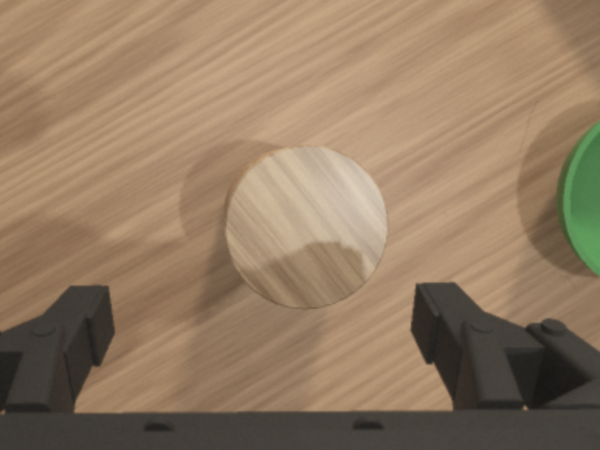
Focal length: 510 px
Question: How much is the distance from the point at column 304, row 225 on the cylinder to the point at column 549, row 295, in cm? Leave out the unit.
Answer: 15.6

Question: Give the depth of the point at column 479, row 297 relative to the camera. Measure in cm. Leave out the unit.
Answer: 26.6

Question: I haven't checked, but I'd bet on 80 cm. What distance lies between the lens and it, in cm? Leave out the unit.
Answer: 26.6

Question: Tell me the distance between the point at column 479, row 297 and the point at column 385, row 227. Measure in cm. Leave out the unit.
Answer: 10.3

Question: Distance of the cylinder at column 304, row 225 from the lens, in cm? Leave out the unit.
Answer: 18.4

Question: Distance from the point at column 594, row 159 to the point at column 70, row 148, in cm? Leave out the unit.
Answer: 25

